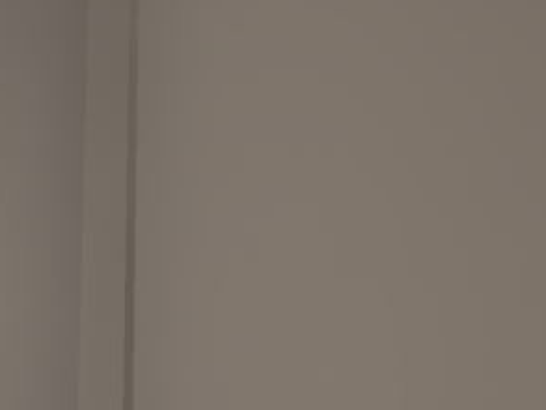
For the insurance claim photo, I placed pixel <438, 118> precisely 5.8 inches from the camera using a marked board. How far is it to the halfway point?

2.9 inches

